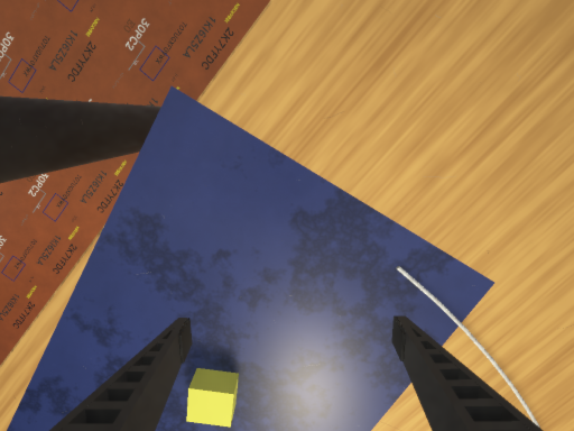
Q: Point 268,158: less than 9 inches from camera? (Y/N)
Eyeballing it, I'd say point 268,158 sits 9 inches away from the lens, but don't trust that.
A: N
